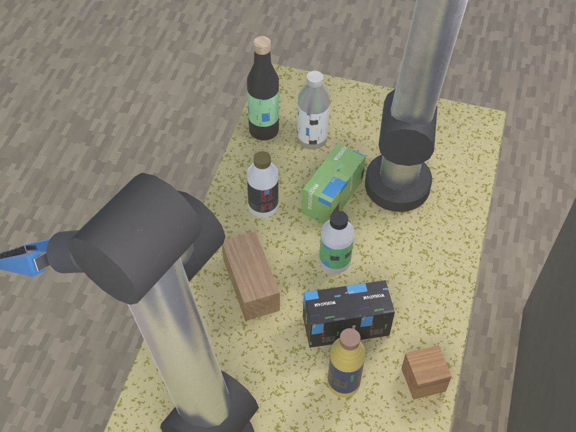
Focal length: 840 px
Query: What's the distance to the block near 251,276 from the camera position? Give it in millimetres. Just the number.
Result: 1405
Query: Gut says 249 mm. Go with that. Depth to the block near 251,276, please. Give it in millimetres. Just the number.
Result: 1405
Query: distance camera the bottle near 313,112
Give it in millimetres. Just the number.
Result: 1564
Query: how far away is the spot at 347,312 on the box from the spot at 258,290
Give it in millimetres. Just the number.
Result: 154
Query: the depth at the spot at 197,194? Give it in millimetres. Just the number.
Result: 2499
